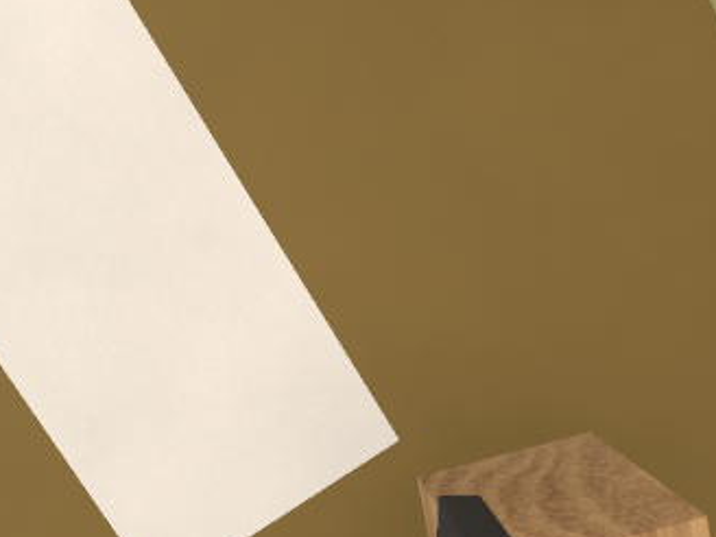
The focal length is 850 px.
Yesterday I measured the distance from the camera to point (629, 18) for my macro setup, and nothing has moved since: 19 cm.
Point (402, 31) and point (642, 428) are 11 cm apart.
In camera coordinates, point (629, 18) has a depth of 19 cm.
